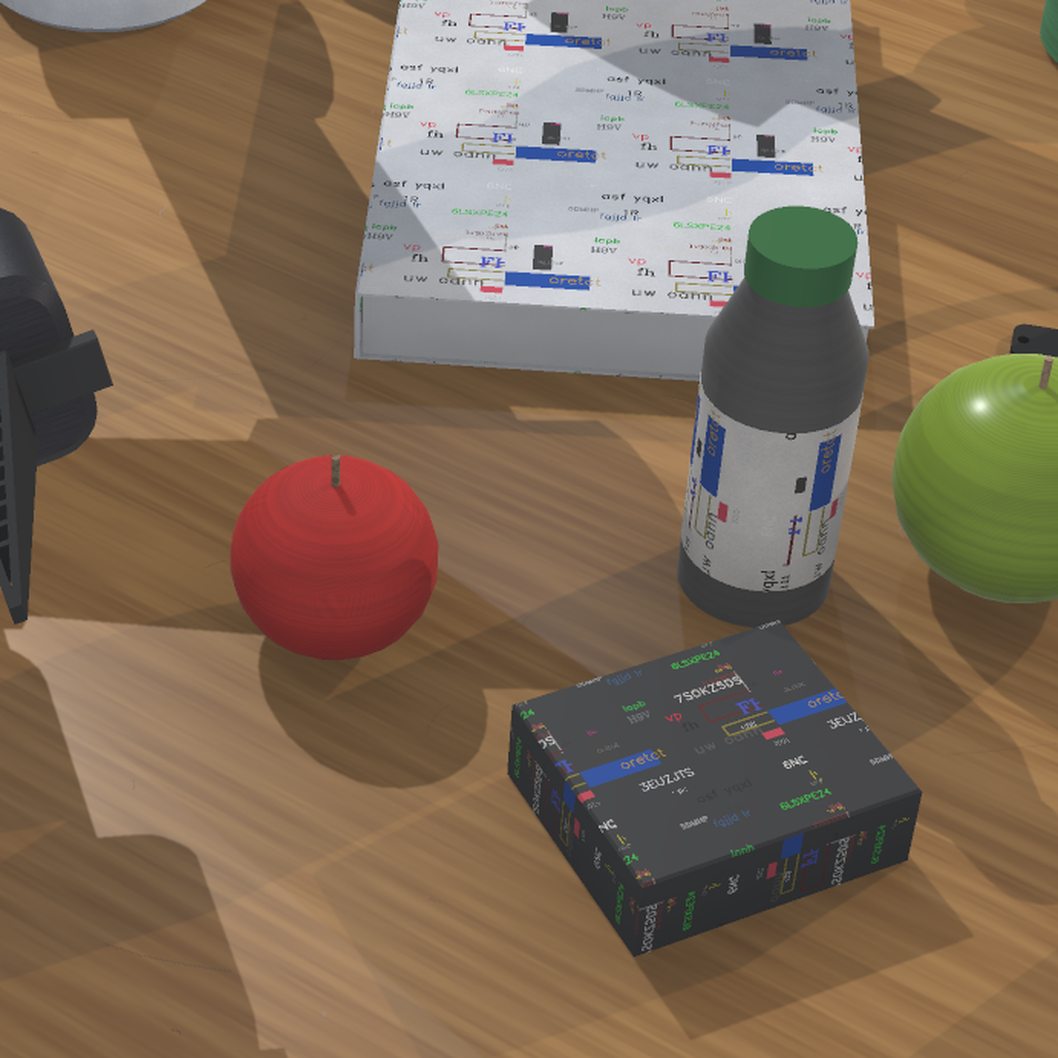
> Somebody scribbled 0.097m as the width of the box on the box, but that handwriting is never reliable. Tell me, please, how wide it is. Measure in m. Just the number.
0.092
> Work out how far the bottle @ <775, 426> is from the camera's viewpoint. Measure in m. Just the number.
0.8
